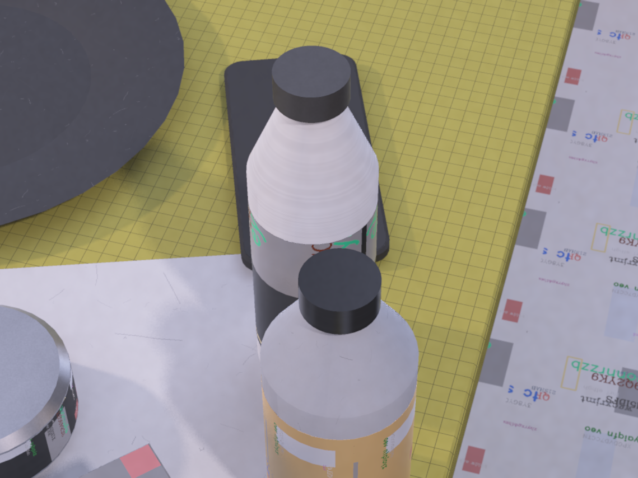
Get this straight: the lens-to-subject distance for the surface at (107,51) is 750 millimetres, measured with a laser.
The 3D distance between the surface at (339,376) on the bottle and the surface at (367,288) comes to 33 millimetres.
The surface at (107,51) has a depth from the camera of 750 millimetres.
